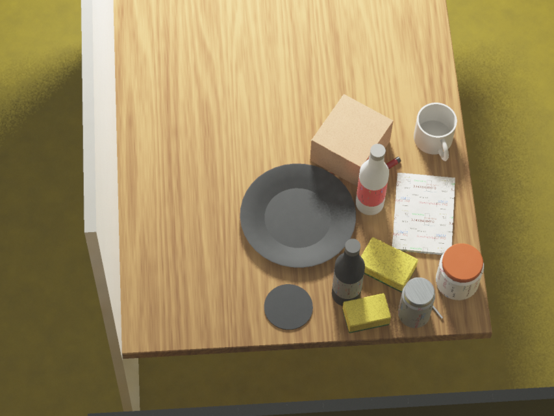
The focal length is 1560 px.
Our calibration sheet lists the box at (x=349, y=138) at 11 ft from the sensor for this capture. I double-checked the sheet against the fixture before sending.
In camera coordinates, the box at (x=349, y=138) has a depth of 11 ft.
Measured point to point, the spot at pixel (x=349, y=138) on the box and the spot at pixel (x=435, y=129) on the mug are 0.8 ft apart.
